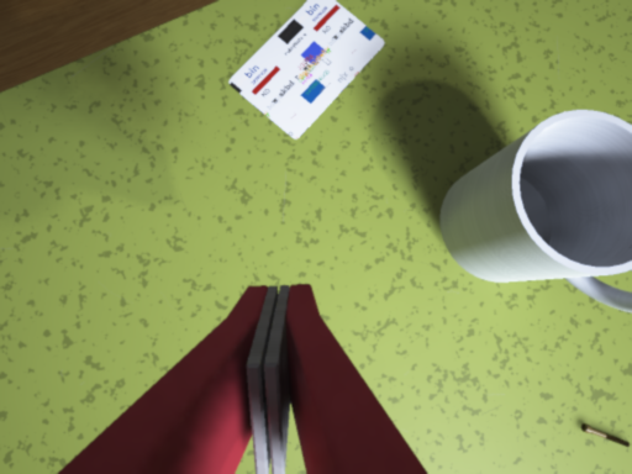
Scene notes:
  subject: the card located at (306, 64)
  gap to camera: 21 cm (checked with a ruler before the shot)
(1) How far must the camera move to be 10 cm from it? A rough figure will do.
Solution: 11 cm
